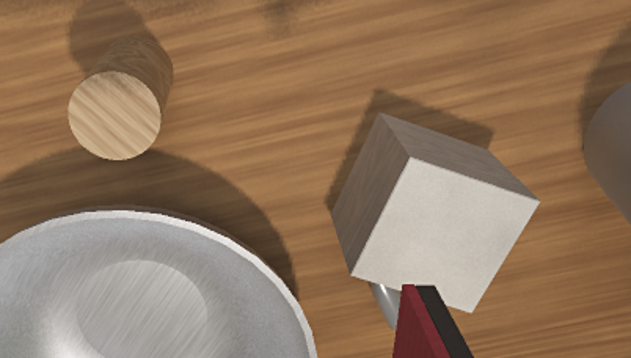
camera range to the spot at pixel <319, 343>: 0.32m
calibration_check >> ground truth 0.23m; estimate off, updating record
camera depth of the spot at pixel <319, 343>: 0.23m
